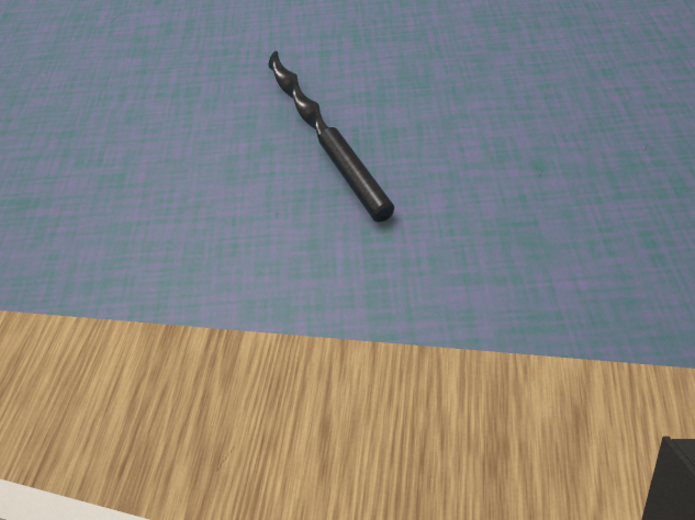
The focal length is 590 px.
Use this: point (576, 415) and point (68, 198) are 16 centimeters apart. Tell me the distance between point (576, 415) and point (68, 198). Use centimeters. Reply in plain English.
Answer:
The distance from point (576, 415) to point (68, 198) is 16 centimeters.
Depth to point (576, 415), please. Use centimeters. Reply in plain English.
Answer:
The camera sees point (576, 415) at a depth of 13 centimeters.
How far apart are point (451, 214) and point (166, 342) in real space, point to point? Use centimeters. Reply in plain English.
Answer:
From point (451, 214) to point (166, 342) it is 9 centimeters.
